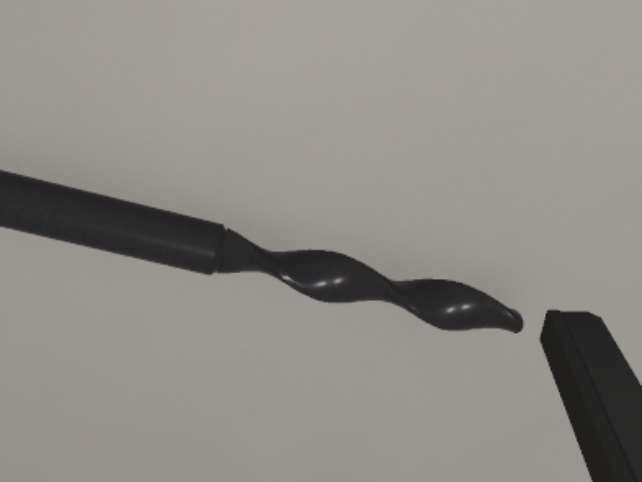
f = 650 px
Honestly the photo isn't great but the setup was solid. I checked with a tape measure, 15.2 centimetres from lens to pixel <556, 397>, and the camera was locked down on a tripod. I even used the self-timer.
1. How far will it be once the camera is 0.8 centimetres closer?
14.4 centimetres.
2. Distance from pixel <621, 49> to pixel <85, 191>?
9.7 centimetres.
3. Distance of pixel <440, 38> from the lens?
10.8 centimetres.
